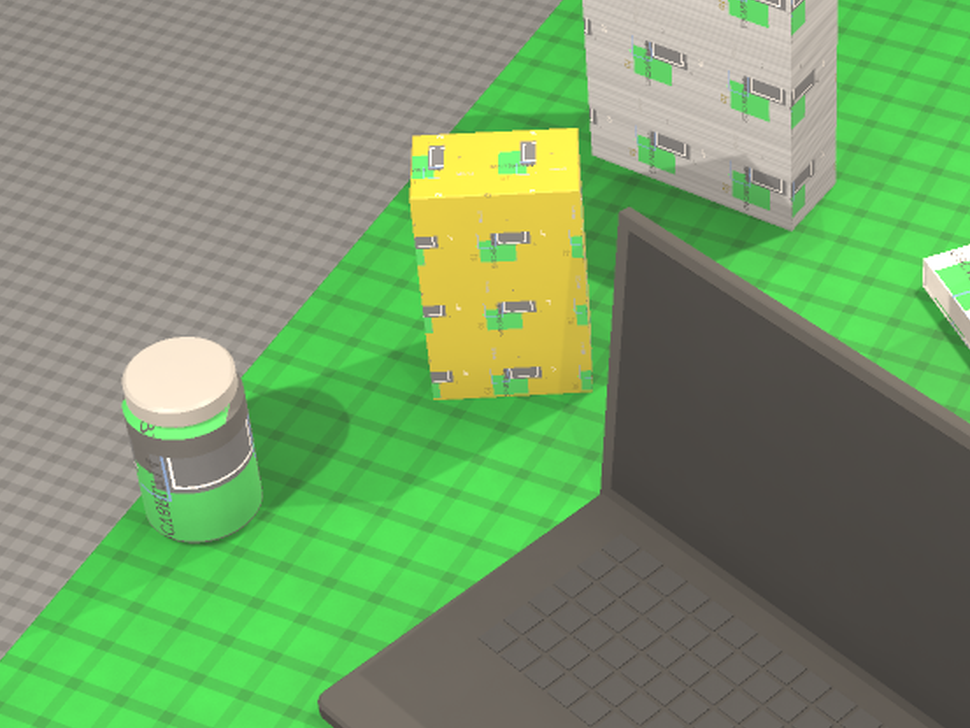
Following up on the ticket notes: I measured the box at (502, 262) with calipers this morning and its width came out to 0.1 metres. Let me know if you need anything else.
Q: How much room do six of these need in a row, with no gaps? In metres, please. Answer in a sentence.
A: Going by the figure you gave, it's 0.6 metres.
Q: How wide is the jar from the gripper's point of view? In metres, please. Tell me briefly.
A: 0.07 metres wide.
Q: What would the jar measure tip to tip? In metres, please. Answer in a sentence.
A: It's 0.12 metres long.
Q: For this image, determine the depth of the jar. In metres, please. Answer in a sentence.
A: The camera is 1.58 metres from the jar.
